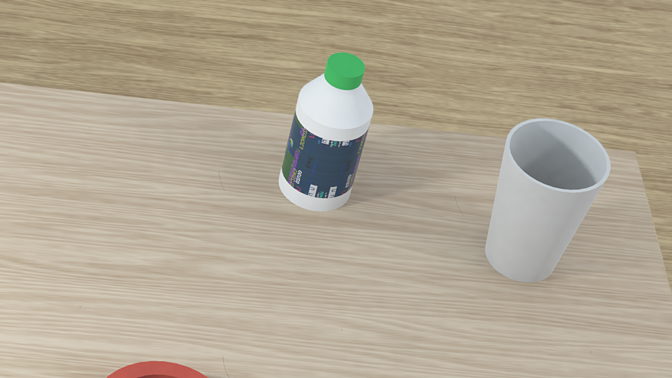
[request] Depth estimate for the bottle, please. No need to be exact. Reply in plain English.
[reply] Somewhere near 1.5 meters.
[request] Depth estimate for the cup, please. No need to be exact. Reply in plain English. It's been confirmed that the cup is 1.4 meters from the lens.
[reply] Based on your figure, 1.4 meters.
